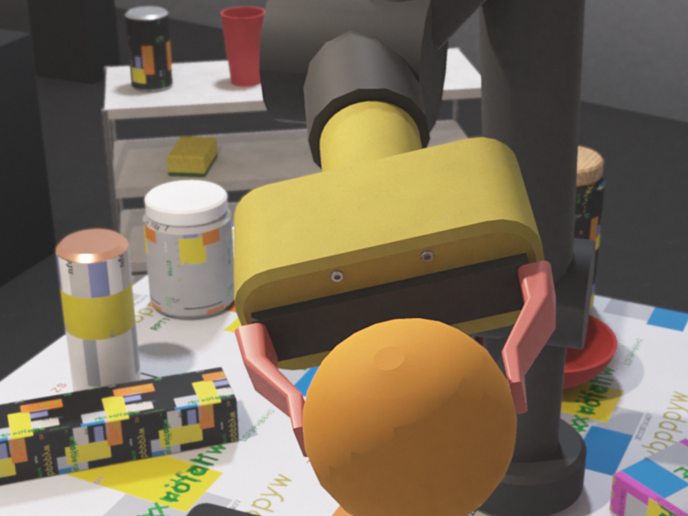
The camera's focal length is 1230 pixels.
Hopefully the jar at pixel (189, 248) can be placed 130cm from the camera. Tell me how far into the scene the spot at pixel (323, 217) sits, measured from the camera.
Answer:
about 47.1cm
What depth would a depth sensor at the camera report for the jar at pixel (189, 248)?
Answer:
about 104.2cm
